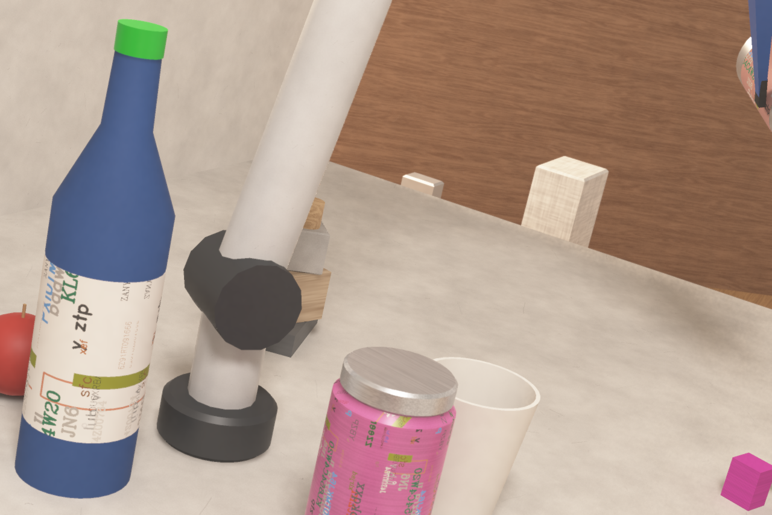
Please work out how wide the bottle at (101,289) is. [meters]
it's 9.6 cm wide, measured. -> 0.096
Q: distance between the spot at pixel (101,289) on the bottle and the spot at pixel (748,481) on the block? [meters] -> 0.699
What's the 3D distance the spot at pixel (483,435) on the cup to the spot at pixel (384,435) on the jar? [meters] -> 0.167
